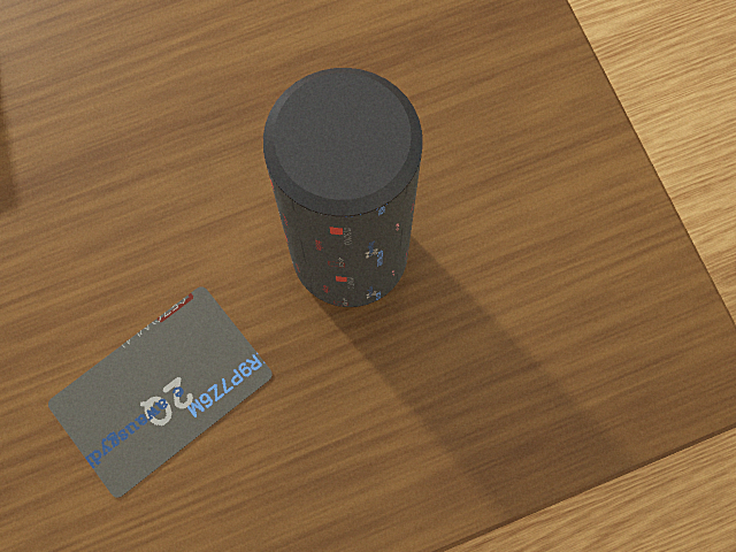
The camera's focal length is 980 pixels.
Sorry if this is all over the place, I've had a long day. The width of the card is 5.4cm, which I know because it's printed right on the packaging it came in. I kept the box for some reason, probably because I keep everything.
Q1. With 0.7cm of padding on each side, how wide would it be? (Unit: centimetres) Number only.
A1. 6.8

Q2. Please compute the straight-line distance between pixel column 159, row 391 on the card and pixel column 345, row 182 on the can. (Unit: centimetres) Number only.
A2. 16.7

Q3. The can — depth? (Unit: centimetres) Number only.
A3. 32

